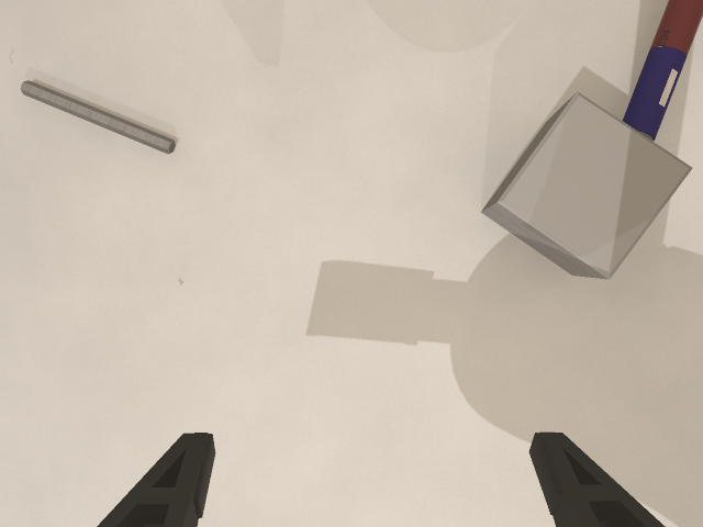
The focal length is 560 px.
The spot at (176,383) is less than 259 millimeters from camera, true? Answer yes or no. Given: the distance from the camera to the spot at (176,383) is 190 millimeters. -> yes
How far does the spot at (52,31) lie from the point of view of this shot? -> 193 millimeters.
